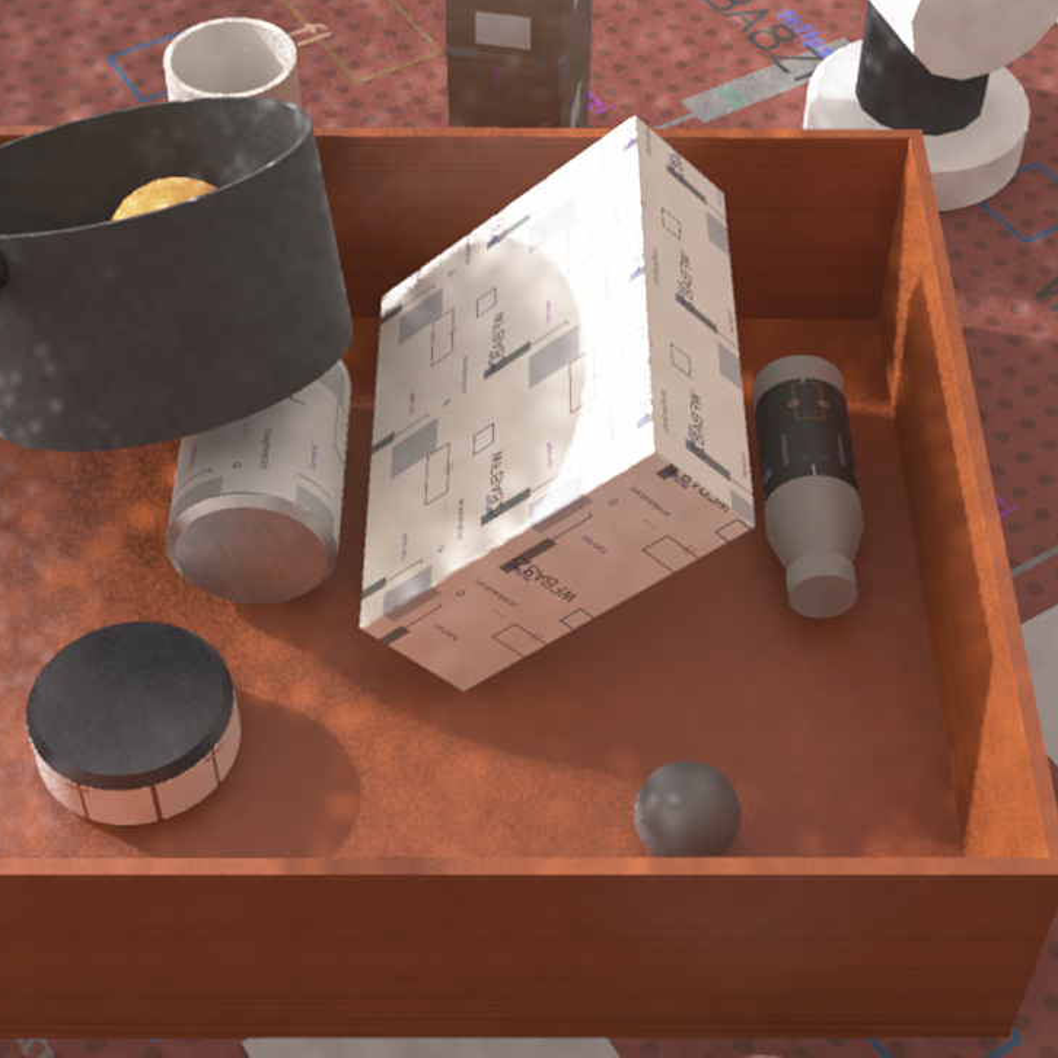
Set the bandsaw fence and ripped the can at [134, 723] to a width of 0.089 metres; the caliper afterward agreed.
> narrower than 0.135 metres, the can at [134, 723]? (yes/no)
yes
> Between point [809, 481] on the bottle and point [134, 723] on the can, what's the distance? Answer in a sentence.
The distance from point [809, 481] on the bottle to point [134, 723] on the can is 0.332 metres.
